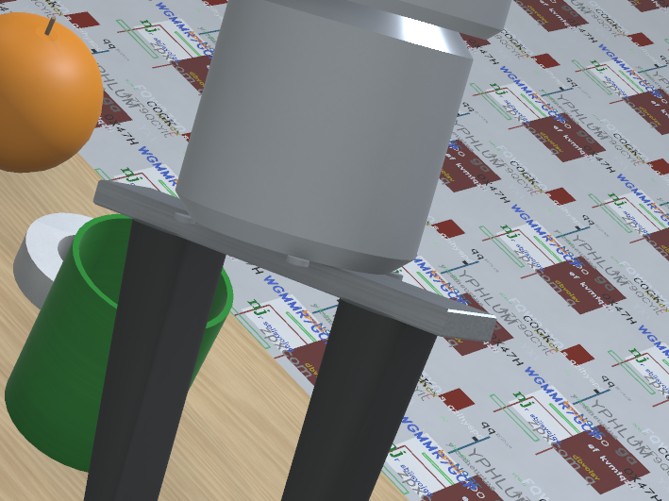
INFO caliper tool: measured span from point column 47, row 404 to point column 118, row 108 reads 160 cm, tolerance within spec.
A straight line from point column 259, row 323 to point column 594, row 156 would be 66.2 cm long.
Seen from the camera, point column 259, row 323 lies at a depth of 248.3 cm.
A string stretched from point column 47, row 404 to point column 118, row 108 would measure 160 cm.
